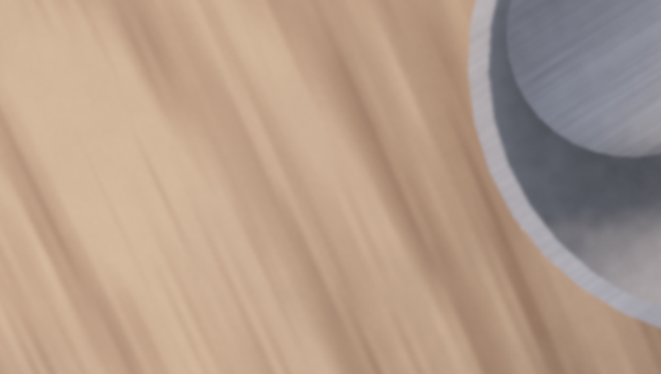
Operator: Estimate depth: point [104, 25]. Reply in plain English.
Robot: Close to 23.5 centimeters.
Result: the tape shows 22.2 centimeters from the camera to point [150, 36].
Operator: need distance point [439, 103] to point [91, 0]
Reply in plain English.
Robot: 7.6 centimeters
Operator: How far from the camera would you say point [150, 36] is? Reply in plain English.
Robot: That's 22.2 centimeters.
